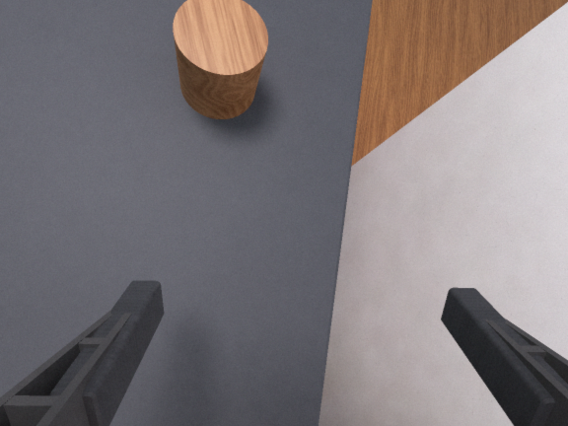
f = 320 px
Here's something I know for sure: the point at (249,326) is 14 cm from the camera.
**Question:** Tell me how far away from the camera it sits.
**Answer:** 14 cm.

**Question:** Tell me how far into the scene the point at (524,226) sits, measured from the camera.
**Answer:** Approximately 36.1 cm.

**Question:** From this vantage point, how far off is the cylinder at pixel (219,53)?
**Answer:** Approximately 12.1 cm.

